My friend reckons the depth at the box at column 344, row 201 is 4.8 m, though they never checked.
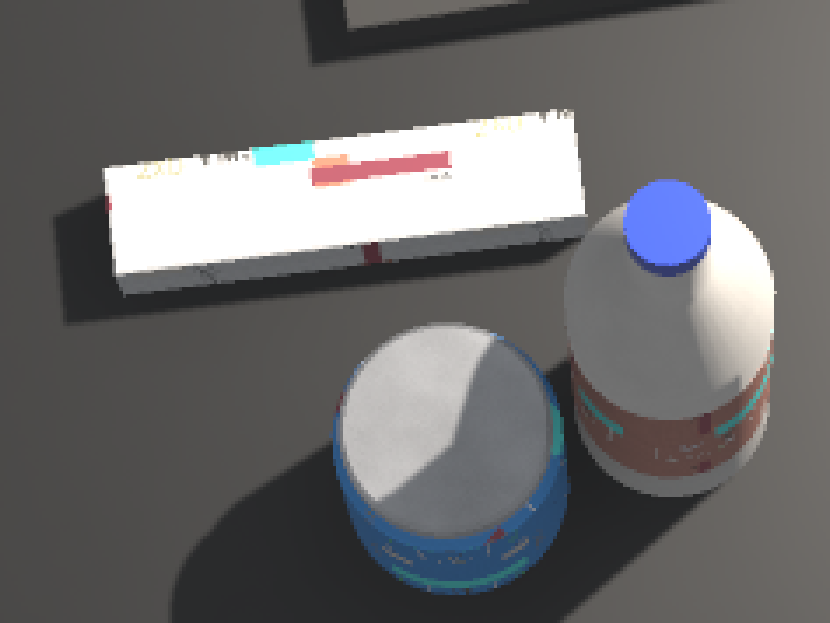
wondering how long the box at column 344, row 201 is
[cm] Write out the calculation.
Depth ≈ 227.9 cm
Opposite edges: (109, 232), (578, 172)
Size in pixels = √((578 - 109)² + (232 - 172)²) = 473 px
Focal length ≈ 5880 px
Real size = depth · size in pixels / focal length = 227.9 · 473 / 5880 = 18.3 cm
